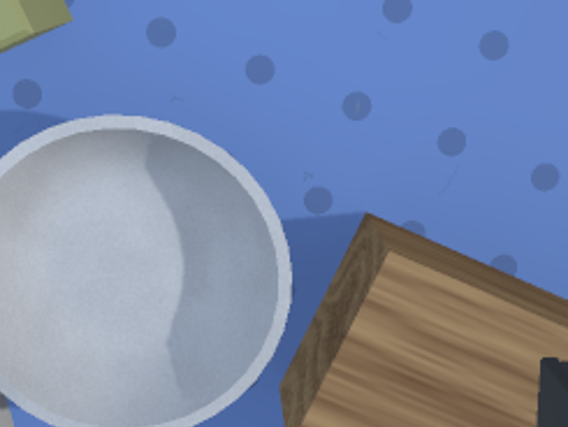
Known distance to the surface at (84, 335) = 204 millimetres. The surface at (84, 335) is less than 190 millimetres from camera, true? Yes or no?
no
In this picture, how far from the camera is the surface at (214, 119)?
~196 millimetres
